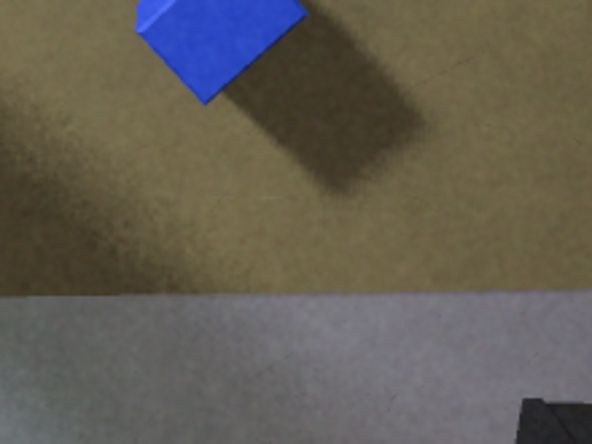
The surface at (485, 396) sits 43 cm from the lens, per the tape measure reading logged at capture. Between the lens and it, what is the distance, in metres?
0.43 m

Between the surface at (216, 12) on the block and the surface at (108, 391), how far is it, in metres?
0.191 m

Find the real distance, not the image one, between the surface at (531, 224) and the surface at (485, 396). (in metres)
0.087 m

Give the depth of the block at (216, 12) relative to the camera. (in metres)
0.289 m

